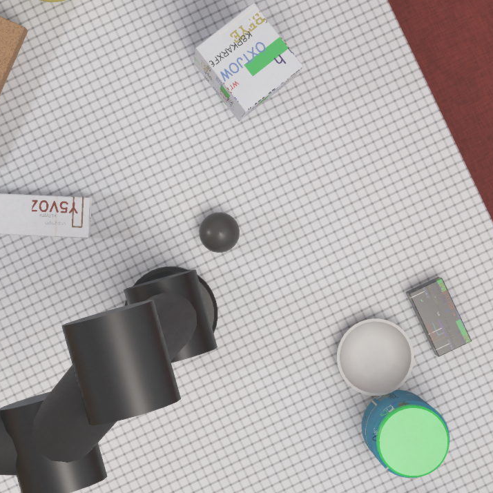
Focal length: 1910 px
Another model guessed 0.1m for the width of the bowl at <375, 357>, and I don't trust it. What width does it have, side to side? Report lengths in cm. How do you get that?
Depth ~ 200.3 cm
Opposite edges: (337, 356), (413, 356)
Span in pixels = 413 - 337 = 76 px
Physical span = depth * span in pixels / focal length = 200.3 * 76 / 1910 = 8.0 cm
